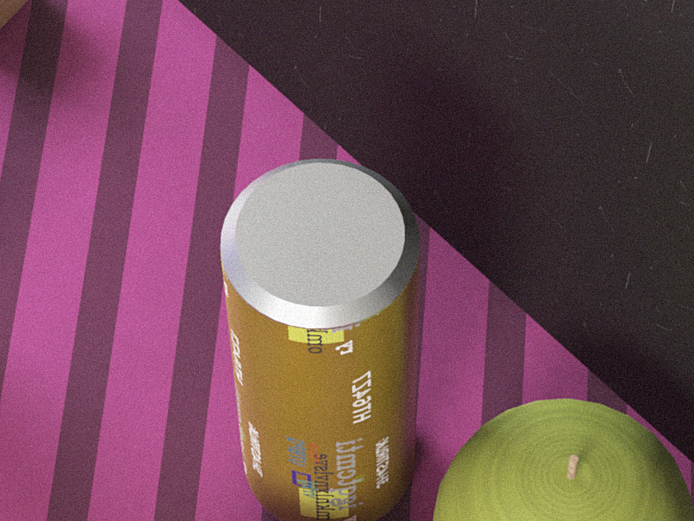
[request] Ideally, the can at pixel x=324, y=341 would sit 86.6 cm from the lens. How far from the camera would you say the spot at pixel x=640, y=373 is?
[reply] 75.2 cm
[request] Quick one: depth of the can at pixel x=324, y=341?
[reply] 64.5 cm
